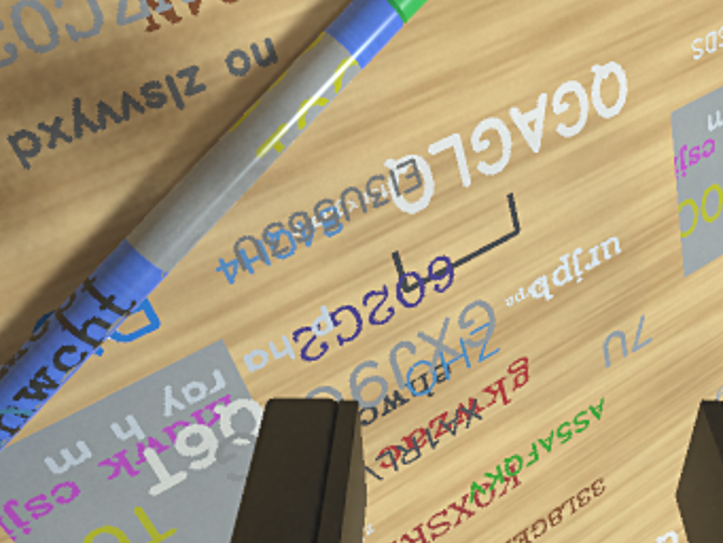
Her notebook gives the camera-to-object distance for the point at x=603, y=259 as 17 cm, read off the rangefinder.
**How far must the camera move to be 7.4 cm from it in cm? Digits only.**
9.6

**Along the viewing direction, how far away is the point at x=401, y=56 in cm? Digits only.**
13.2

